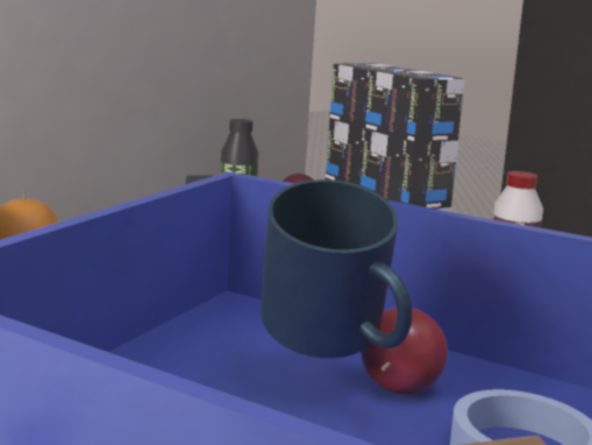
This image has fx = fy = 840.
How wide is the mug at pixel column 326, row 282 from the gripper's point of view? 9 cm
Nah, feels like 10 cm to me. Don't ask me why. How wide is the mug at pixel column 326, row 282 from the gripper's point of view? 9 cm
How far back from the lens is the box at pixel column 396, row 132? 92.4 cm
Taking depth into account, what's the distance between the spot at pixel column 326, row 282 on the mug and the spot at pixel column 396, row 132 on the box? 40.4 cm
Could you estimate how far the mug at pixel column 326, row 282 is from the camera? 55.6 cm
